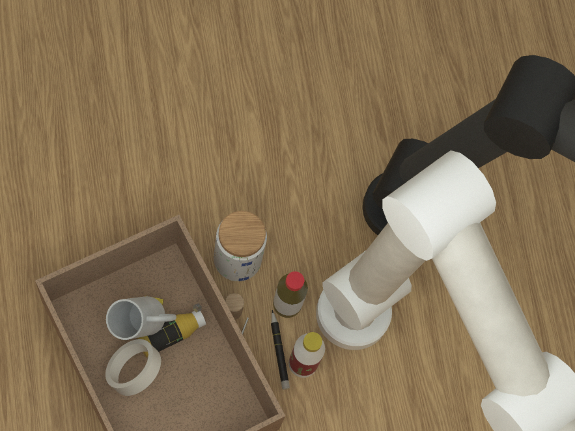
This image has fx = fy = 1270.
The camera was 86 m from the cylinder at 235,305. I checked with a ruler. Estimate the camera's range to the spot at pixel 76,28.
~2.36 m
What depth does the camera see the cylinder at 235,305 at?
86 m can't be right. It looks like about 2.15 m.
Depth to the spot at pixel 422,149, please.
~2.05 m
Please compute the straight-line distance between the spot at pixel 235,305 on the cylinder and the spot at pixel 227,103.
~0.4 m
